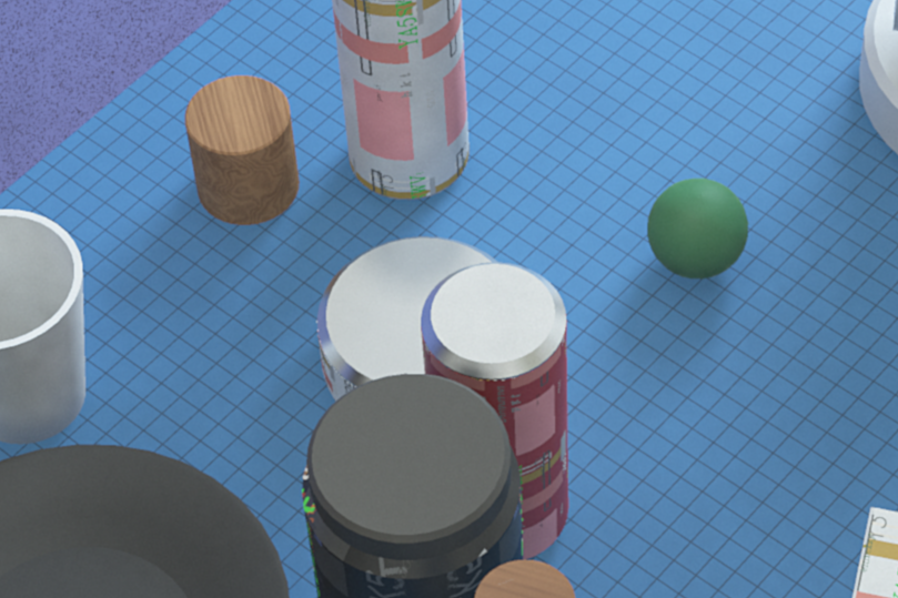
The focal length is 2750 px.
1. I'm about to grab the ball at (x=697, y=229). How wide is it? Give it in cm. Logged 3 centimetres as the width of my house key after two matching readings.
Probably around 4.2 centimetres.
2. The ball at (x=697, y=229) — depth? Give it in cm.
Close to 113.9 centimetres.
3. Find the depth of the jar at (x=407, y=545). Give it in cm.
The jar at (x=407, y=545) sits about 92.6 centimetres away.
